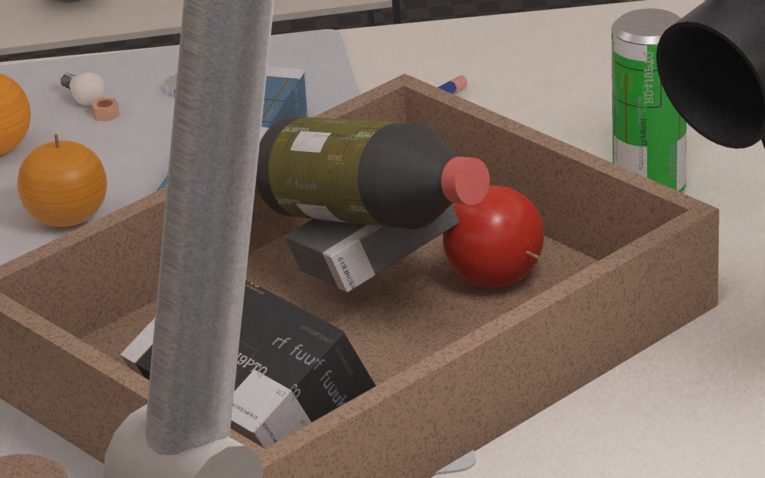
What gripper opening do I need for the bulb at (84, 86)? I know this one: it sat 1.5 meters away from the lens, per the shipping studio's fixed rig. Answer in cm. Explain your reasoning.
Depth ≈ 150.0 cm (given)
Edges: (69, 89), (104, 89)
Size in the image = 104 − 69 = 35 px
Focal length ≈ 2670 px
Actual size = depth × size in the image ÷ focal length = 150.0 × 35 ÷ 2670 = 2.0 cm
